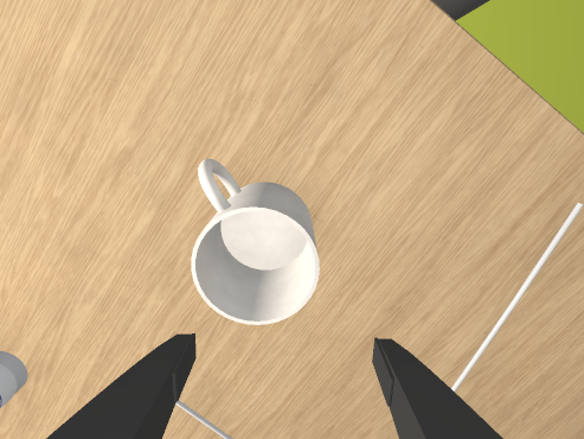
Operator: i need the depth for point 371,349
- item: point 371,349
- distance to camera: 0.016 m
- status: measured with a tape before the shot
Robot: I think there's been a mix-up: it looks like 0.359 m, not 0.016 m.
